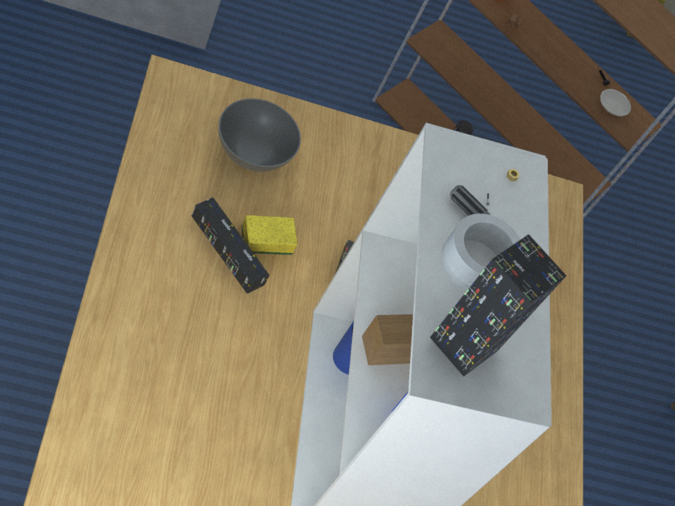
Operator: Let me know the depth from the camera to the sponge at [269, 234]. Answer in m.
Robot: 2.29 metres.
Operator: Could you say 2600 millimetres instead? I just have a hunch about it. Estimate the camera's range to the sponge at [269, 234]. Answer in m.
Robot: 2.29 metres.
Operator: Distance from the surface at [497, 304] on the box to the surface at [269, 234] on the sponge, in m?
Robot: 0.9 metres.
